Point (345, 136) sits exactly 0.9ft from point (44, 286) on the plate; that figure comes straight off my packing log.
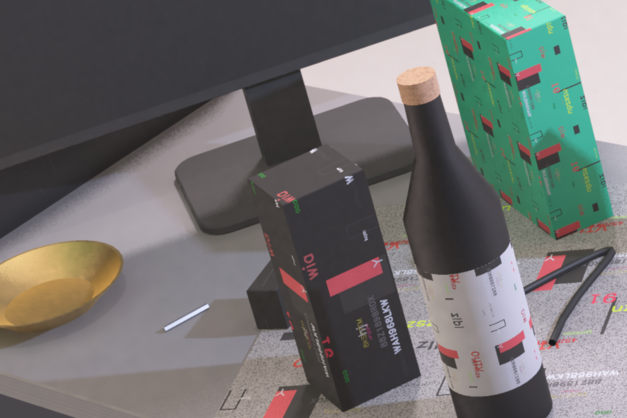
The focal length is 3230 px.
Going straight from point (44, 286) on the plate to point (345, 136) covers 0.9ft.
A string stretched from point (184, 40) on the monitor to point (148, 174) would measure 0.6ft.
